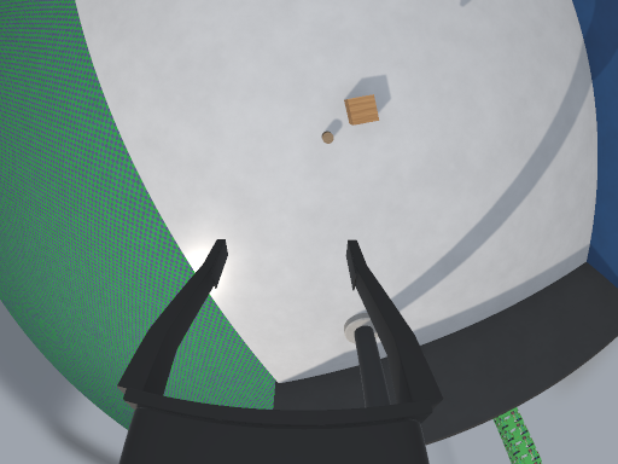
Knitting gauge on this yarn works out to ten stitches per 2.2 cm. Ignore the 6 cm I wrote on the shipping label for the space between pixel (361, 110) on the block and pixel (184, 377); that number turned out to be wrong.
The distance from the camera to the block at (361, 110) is 38 cm.
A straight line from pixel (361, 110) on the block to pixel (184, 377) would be 271 cm long.
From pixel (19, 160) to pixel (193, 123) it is 226 cm.
